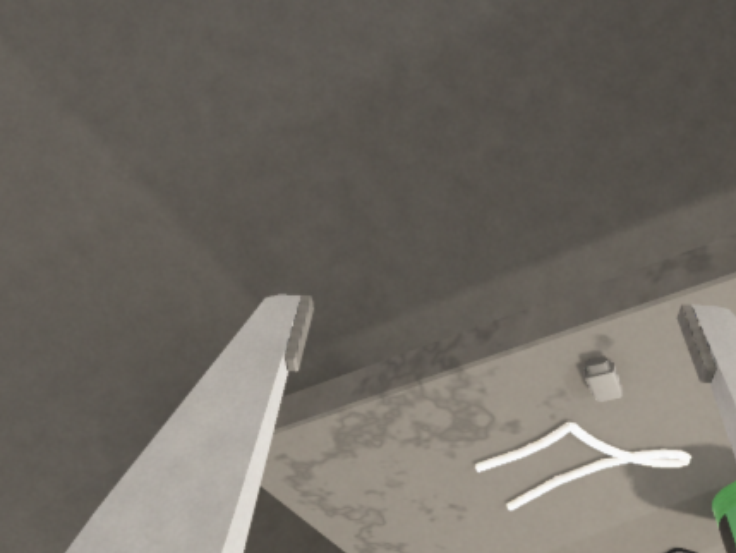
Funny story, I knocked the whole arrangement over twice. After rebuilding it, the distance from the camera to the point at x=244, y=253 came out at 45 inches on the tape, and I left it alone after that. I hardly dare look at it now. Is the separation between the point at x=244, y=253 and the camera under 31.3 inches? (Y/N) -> N
